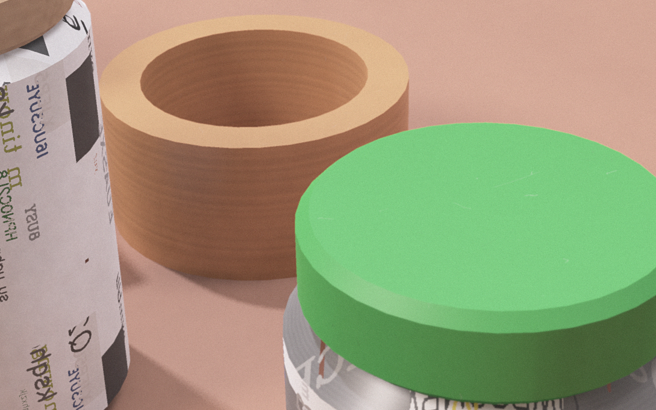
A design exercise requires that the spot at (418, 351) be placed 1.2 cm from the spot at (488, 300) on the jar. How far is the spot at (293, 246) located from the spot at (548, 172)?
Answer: 23.6 cm
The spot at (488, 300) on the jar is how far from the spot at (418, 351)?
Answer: 1.1 cm
